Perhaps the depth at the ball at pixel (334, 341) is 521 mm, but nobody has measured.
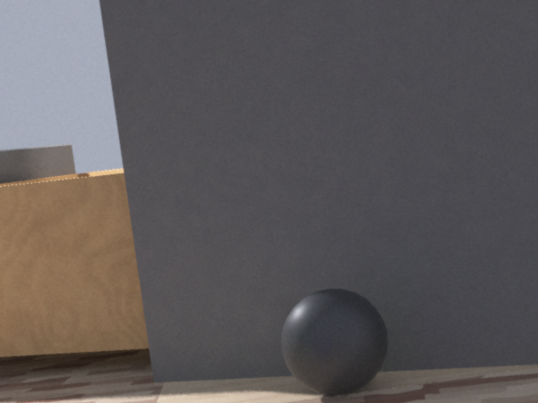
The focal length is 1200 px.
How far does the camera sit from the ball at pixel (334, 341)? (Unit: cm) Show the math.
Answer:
True size ≈ 5.5 cm
Opposite edges: (297, 304), (372, 379)
Size in pixels = √((372 − 297)² + (379 − 304)²) = 106 px
Depth = focal length × true size / size in pixels = 1200 × 5.5 / 106 = 62.3 cm
